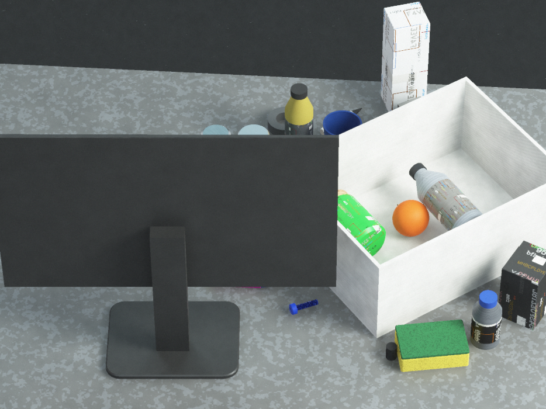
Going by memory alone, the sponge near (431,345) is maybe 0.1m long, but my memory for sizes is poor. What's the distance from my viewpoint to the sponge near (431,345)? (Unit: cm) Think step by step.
True size ≈ 11.6 cm
Edge pixels: (397, 348), (467, 342)
Apparent size = sqrt((467 - 397)^2 + (348 - 342)^2) = 70 px
Focal length ≈ 2400 px
Depth = focal length * true size / apparent size = 2400 * 11.6 / 70 = 397.7 cm
